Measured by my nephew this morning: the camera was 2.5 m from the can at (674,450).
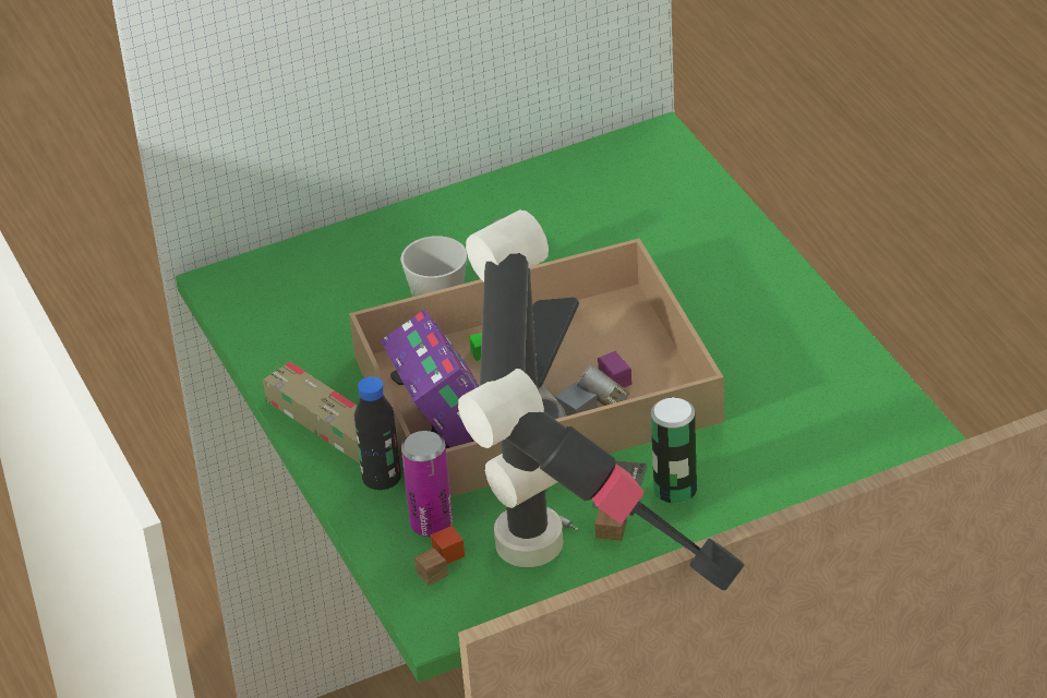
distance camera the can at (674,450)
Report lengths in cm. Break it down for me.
Distance from the camera = 250.0 cm (given)
Answer: 250.0 cm
